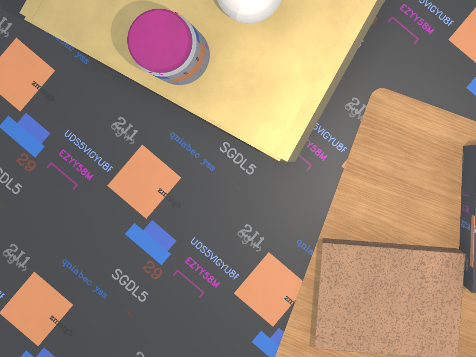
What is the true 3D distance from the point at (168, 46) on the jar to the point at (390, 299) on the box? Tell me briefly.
Somewhere around 0.44 meters.

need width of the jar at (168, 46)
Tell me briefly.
Around 0.061 meters across.

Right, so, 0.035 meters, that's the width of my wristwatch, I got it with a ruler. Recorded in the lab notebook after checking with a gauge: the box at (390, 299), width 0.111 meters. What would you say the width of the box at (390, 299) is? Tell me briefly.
0.111 meters

